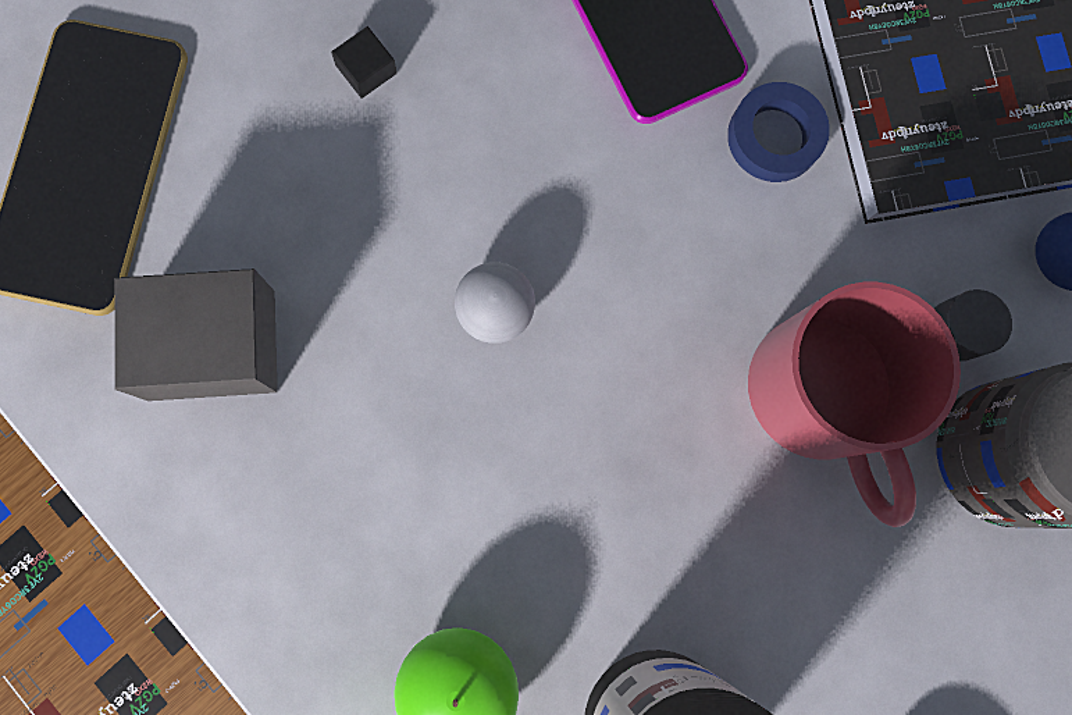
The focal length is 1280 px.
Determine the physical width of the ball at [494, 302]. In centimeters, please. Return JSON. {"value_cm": 4.1}
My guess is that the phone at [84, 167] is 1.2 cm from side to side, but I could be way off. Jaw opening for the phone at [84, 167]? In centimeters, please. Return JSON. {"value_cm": 7.8}
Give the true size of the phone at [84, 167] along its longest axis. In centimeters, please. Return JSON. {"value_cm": 15.9}
